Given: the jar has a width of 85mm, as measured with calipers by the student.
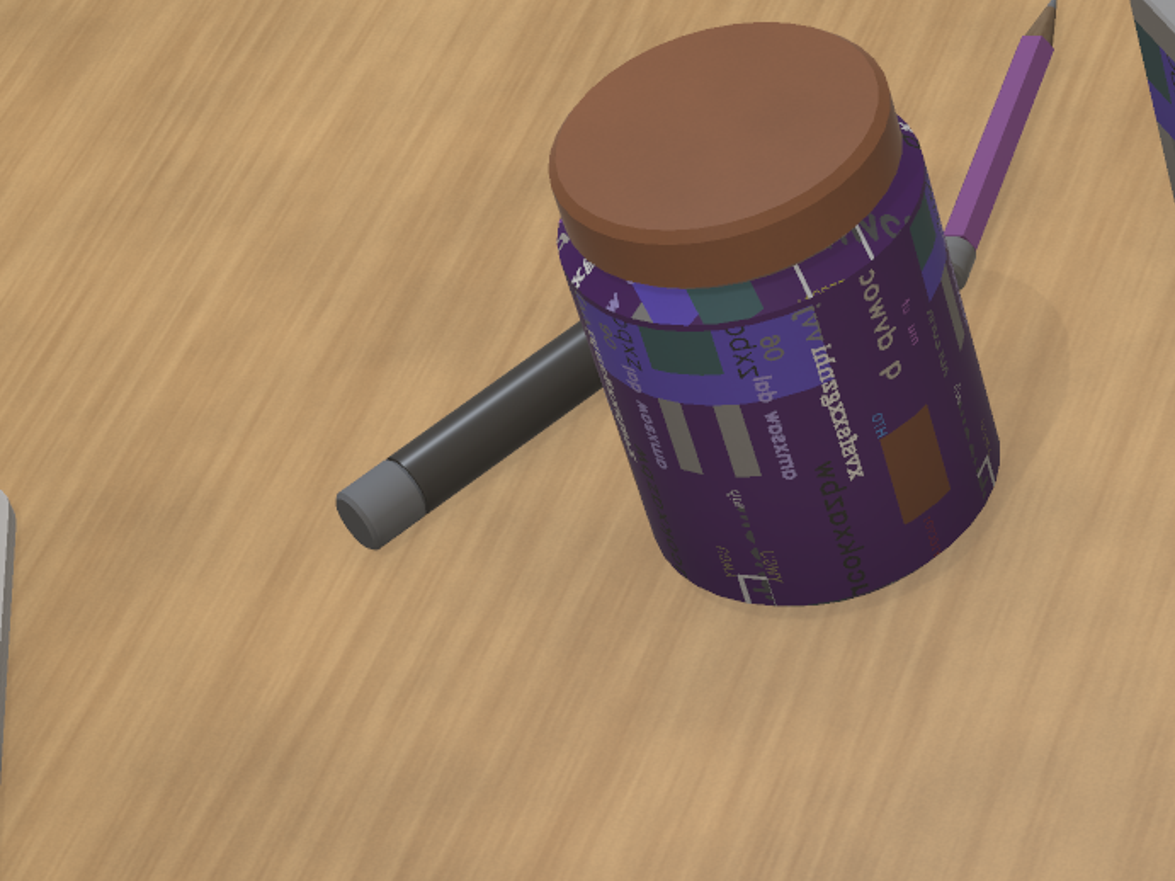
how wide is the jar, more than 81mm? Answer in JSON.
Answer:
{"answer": true}
